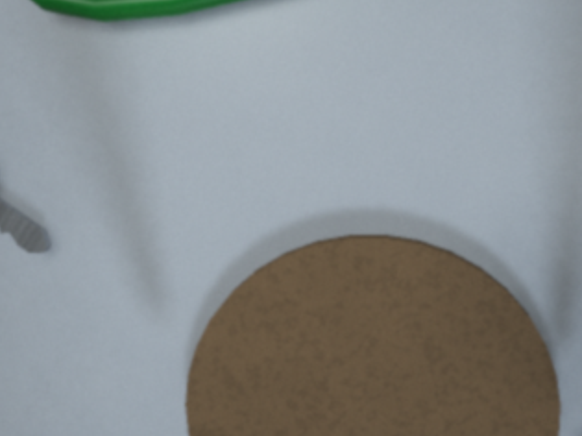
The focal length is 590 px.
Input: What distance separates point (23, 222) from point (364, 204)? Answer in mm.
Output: 88 millimeters.
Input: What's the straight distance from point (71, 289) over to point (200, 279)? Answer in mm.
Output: 35 millimeters.
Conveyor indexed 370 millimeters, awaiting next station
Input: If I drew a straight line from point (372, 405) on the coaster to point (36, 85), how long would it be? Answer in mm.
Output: 118 millimeters.
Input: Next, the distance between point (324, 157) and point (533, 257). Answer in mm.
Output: 59 millimeters.
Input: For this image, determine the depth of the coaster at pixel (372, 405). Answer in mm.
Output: 156 millimeters.
